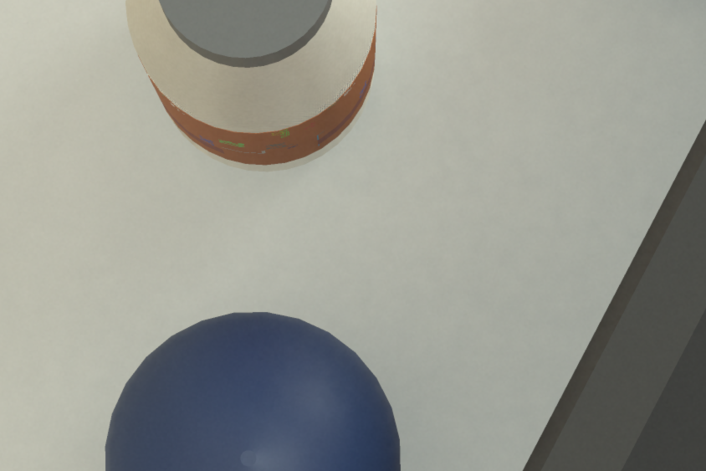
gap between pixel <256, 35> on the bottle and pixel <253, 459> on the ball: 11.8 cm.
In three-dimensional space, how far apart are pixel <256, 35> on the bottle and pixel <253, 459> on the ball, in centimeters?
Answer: 11.8 cm
